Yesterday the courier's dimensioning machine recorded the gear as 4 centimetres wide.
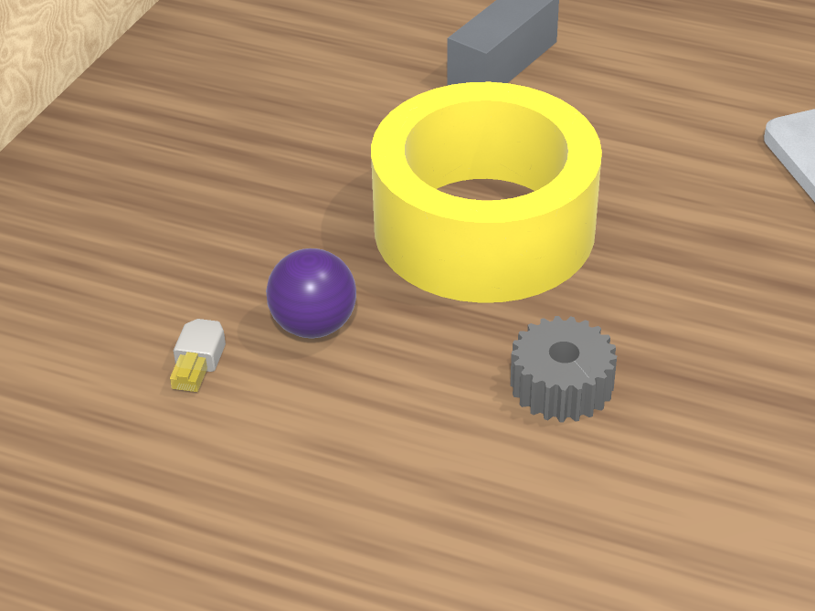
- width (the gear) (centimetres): 4
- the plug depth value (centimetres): 62
